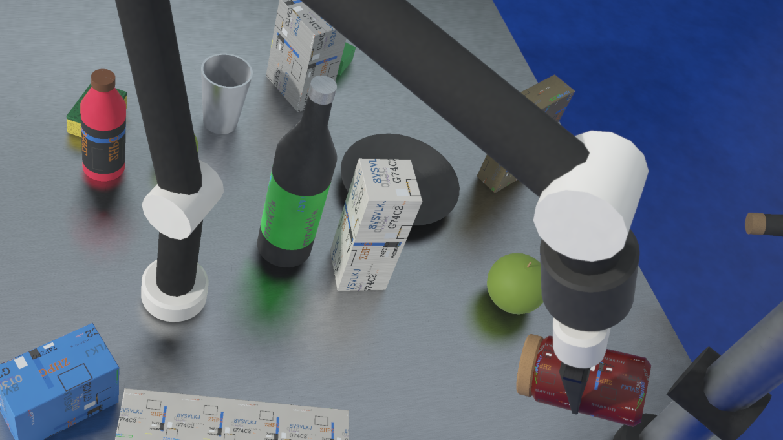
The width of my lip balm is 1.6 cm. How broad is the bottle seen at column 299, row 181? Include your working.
Depth: about 105.3 cm
Edges: (273, 165), (332, 177)
Size in the image = sqrt((332 - 273)^2 + (177 - 165)^2) = 60 px
Focal length: about 870 px
Real size = depth * size in the image / focal length = 105.3 * 60 / 870 = 7.3 cm
